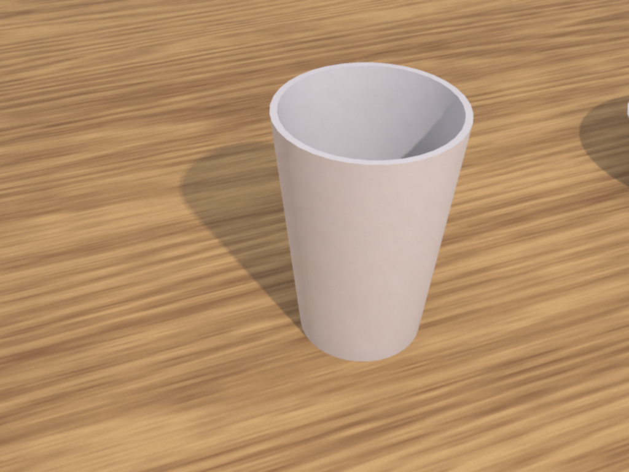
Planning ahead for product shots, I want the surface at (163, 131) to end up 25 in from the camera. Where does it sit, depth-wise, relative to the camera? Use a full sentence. The distance between the lens and the surface at (163, 131) is 21.8 in.
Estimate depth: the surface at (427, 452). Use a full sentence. Relative to the camera, the surface at (427, 452) sits at a depth of 14 in.
